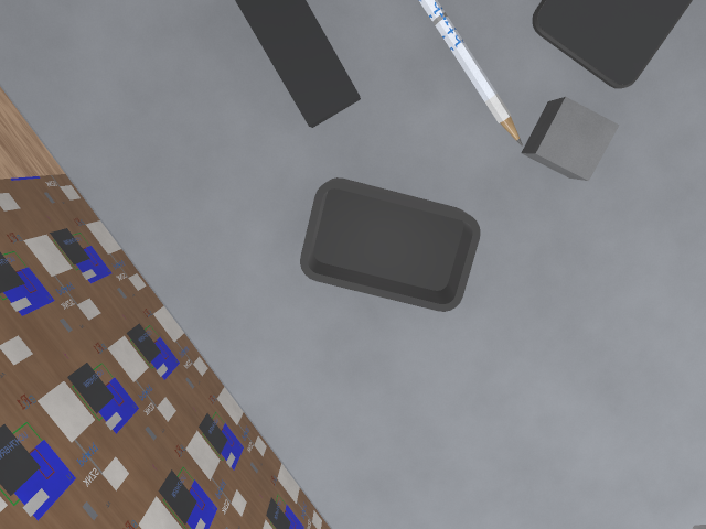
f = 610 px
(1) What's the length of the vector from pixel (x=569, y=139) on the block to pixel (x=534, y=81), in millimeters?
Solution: 53 millimeters
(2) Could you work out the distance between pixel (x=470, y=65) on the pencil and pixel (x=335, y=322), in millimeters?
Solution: 186 millimeters
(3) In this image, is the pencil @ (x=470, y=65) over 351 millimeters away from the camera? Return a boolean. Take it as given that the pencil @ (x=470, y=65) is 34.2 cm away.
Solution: false
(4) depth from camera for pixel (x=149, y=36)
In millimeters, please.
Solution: 353 millimeters
